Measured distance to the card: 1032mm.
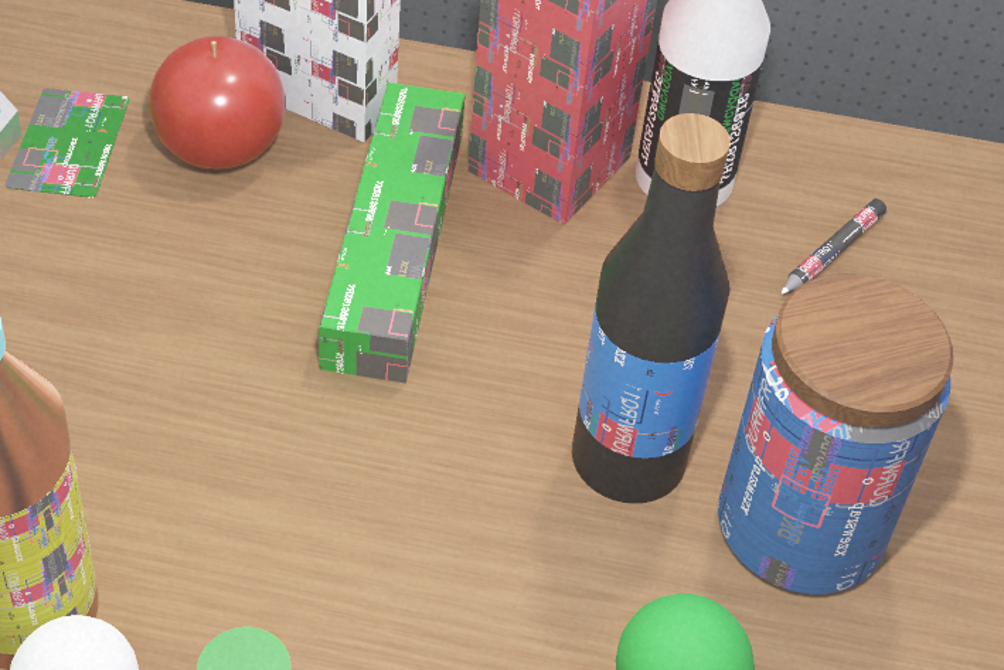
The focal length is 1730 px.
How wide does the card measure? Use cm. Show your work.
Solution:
Depth: about 103.2 cm (from the question)
Edges: (27, 128), (109, 156)
Apparent size = sqrt((109 - 27)^2 + (156 - 128)^2) = 87 px
True size = depth * apparent size / focal length = 103.2 * 87 / 1730 = 5.2 cm
